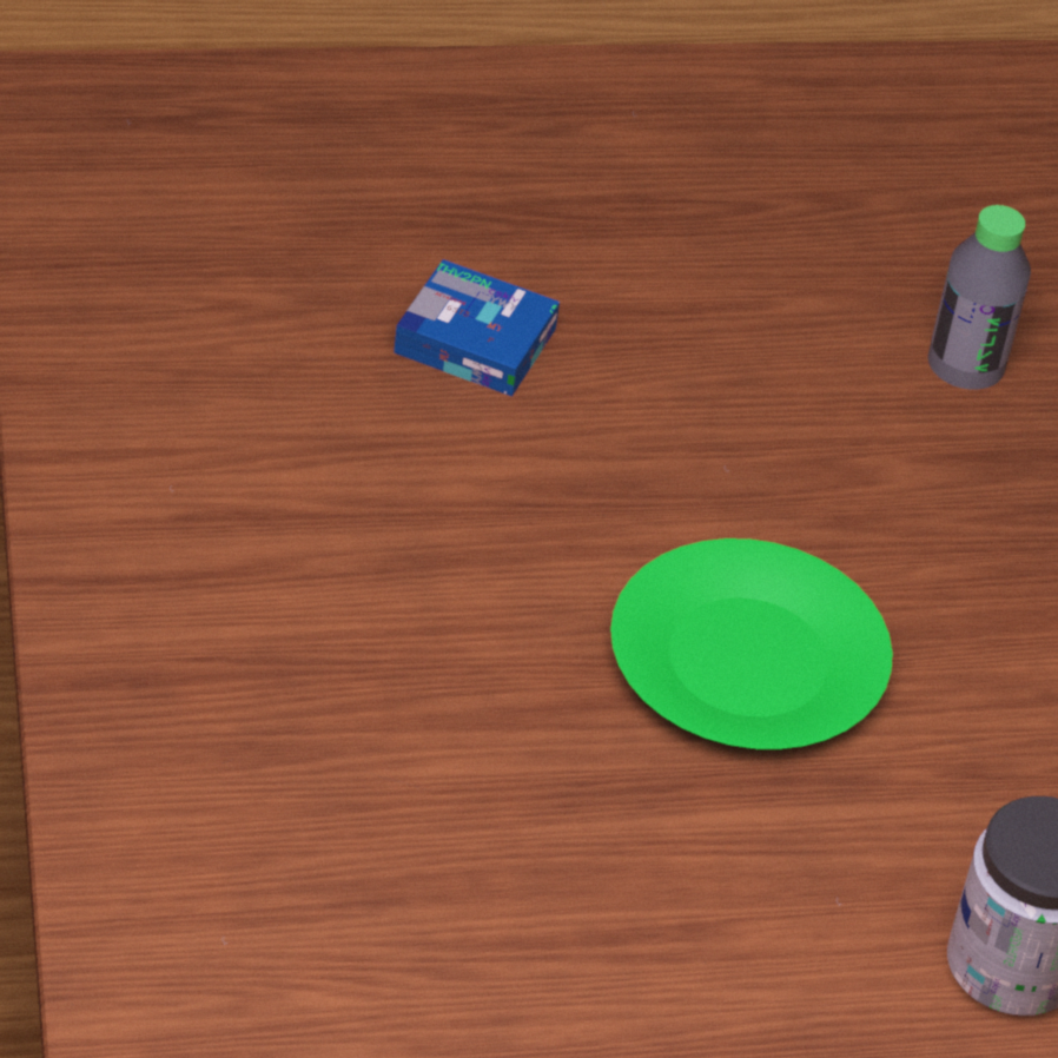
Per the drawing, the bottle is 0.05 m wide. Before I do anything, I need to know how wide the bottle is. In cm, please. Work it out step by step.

True size ≈ 5.0 cm (as stated)
Answer: 5.0 cm
